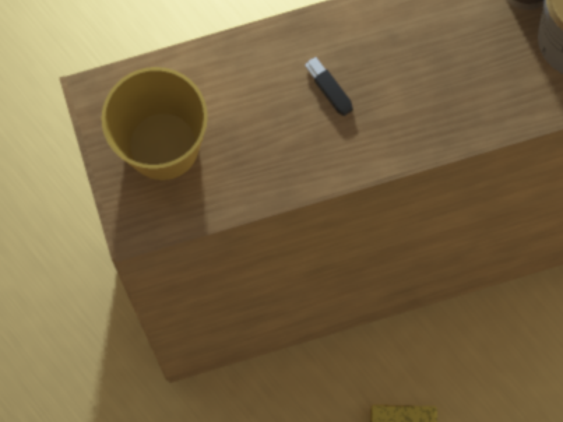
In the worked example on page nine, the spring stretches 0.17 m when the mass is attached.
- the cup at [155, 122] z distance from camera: 2.07 m.
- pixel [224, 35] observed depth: 2.09 m.
